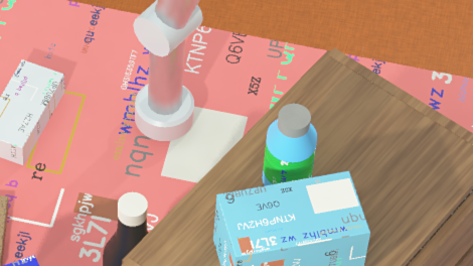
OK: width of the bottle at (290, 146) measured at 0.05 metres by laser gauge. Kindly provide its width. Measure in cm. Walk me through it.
True size = 5.0 cm (given)
Answer: 5.0 cm
